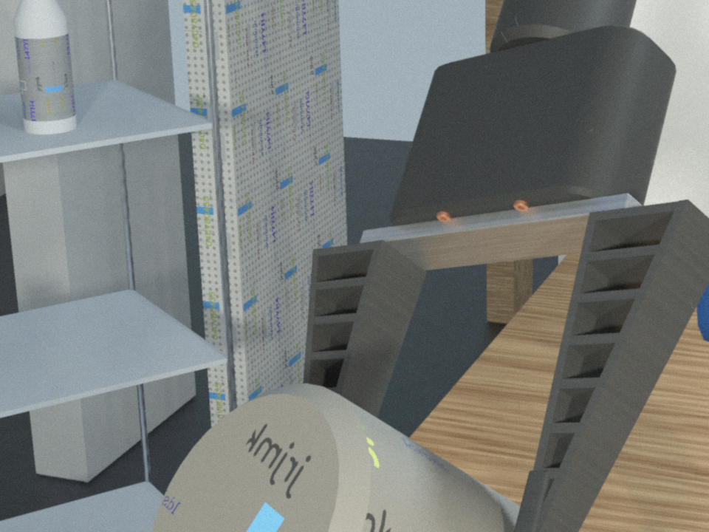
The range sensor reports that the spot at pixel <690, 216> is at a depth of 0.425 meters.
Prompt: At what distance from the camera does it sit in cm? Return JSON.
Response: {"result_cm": 42.5}

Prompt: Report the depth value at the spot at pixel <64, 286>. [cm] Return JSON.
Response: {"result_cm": 258.7}

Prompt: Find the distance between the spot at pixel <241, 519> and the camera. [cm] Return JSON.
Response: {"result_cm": 40.1}

